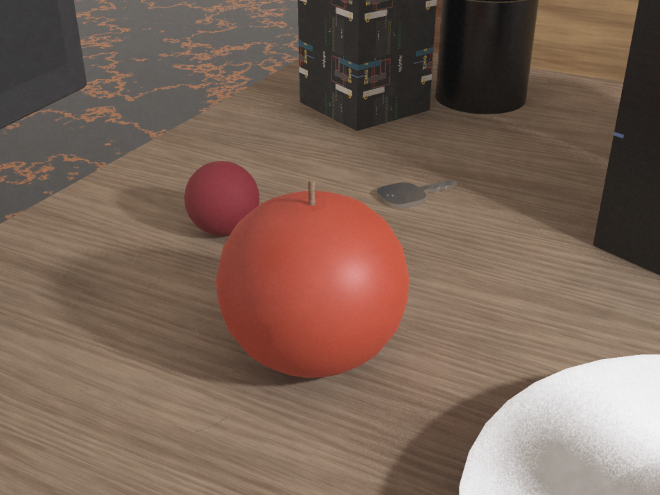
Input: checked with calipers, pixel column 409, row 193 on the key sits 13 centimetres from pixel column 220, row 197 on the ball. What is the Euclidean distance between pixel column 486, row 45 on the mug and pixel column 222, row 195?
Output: I get 27.4 centimetres.
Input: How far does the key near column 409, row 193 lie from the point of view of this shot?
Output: That's 53.7 centimetres.
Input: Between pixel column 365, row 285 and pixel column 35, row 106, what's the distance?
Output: It comes to 14.4 centimetres.
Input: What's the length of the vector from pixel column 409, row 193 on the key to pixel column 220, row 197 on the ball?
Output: It comes to 13 centimetres.
